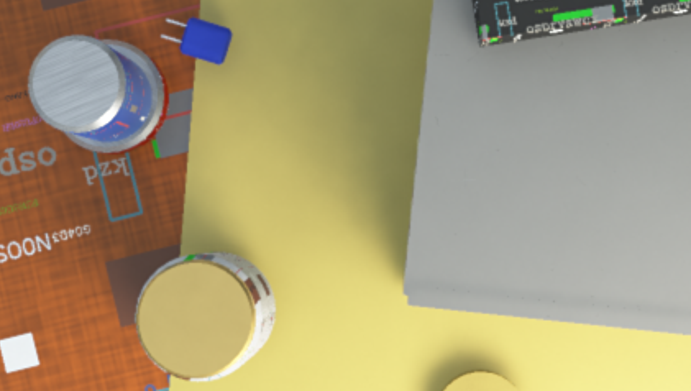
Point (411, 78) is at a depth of 123.9 centimetres.
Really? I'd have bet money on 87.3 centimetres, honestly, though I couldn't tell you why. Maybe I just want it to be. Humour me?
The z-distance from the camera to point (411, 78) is 123.9 centimetres.
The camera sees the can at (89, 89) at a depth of 109 centimetres.
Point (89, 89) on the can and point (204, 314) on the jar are 17 centimetres apart.
